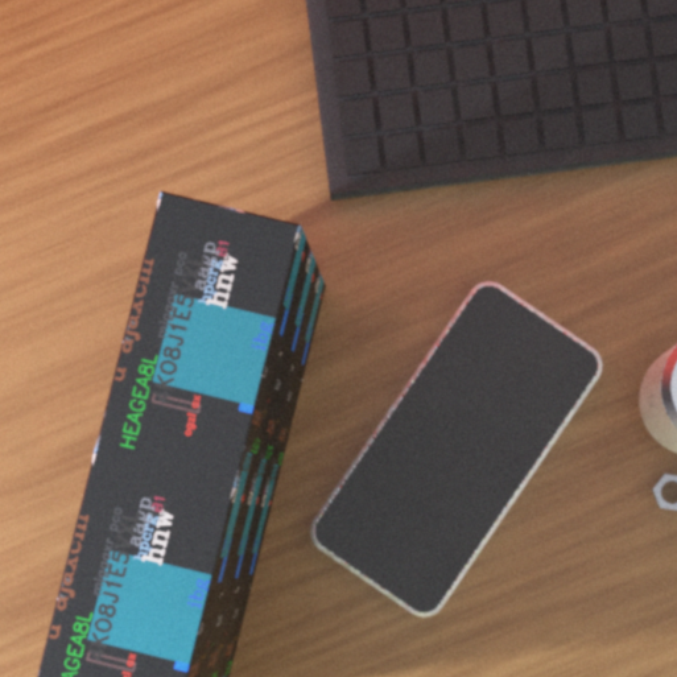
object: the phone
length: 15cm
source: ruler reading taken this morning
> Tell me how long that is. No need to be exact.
15cm
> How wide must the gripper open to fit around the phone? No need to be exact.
~7cm
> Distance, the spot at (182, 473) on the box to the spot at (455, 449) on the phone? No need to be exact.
~29cm
